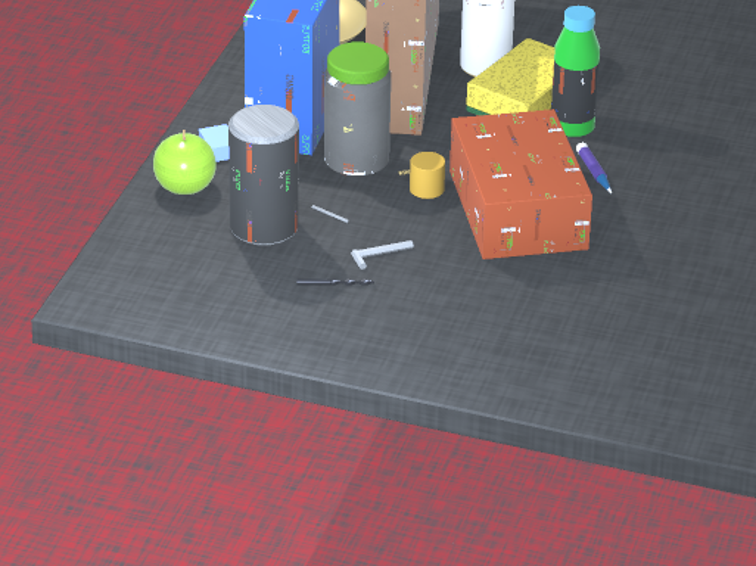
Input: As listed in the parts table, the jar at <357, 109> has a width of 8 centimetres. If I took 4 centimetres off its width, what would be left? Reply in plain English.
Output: It works out to 4 centimetres.
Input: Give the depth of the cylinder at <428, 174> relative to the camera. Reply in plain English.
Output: 369 centimetres.
